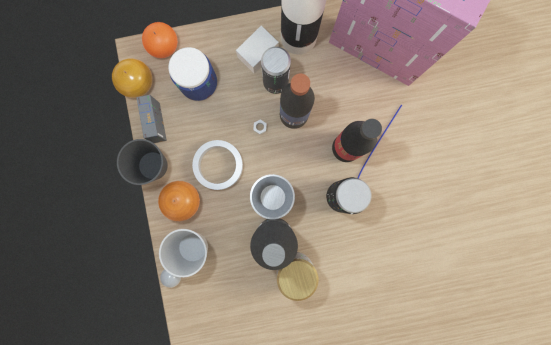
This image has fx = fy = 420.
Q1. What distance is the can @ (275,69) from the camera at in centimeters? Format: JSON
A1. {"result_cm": 74.3}

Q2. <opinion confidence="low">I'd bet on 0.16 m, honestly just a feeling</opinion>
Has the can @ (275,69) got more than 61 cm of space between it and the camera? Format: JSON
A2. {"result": true}

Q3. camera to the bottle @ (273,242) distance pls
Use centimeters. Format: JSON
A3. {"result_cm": 58.2}

